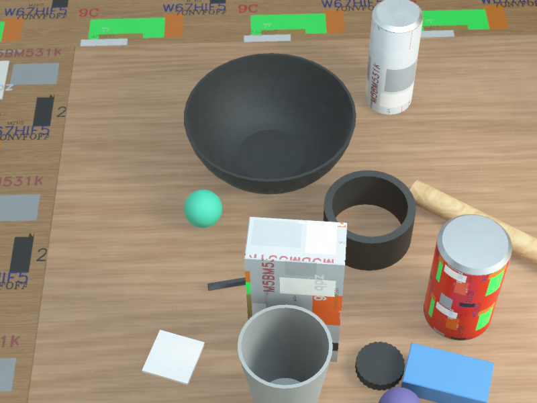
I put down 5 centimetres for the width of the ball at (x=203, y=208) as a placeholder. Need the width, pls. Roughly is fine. 4 centimetres
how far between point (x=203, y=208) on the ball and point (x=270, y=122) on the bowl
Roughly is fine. 16 centimetres
